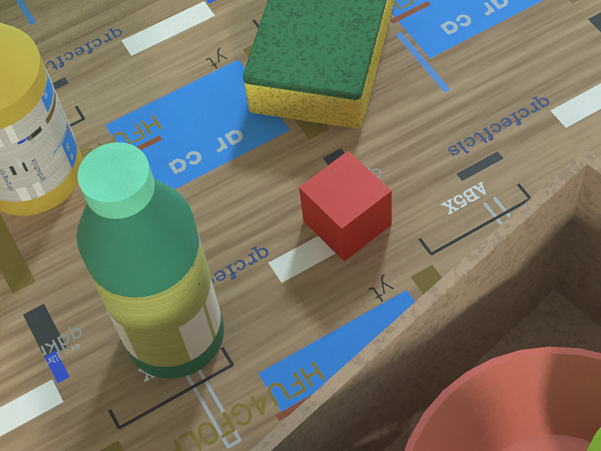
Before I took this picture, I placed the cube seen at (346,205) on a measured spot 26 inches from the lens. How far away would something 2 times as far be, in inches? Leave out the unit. 52
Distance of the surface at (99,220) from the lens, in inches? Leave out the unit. 21.1
